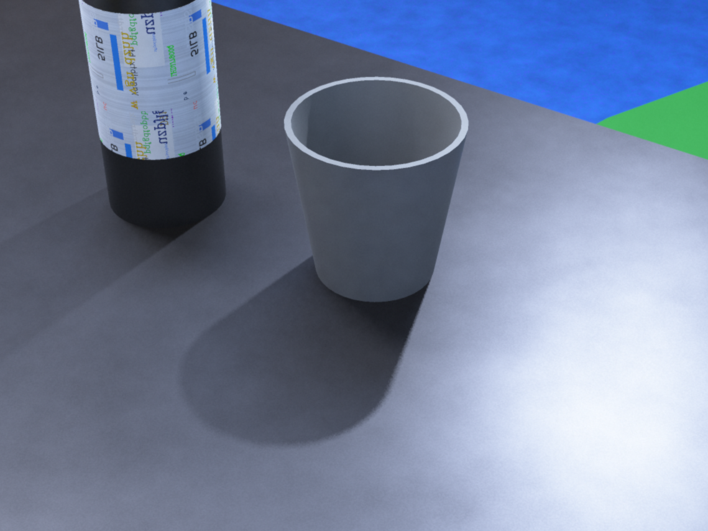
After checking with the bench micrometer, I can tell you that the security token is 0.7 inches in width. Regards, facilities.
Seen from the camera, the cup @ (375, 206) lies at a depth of 20.1 inches.
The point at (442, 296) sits 21.9 inches from the camera.
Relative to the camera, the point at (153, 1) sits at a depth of 20.8 inches.
